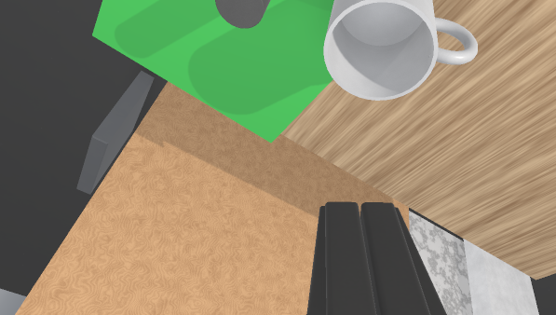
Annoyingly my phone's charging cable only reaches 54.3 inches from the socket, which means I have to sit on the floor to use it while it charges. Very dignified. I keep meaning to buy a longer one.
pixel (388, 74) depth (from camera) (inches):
12.9
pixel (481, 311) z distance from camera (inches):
62.6
